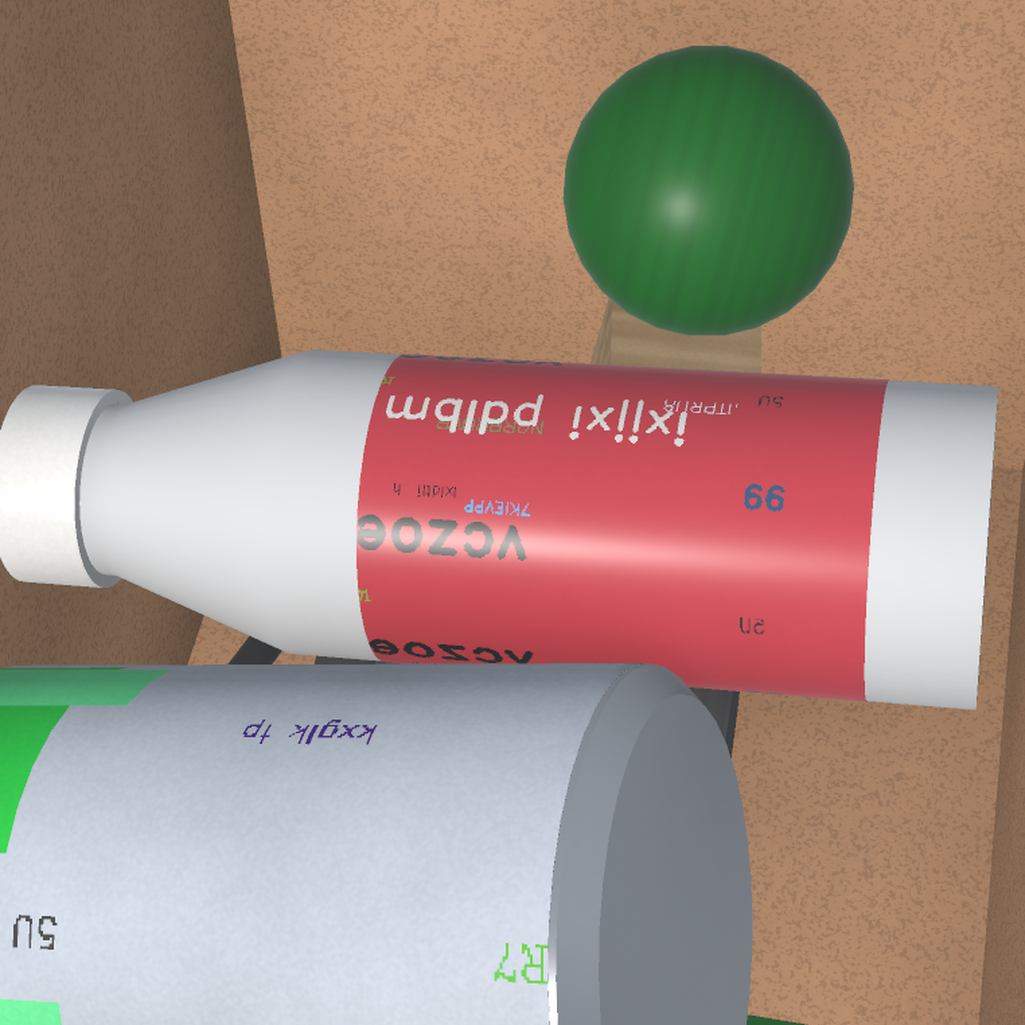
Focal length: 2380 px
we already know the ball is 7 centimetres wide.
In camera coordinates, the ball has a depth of 56 centimetres.
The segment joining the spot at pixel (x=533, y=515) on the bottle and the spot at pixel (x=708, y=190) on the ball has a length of 18 centimetres.
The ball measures 7 centimetres across.
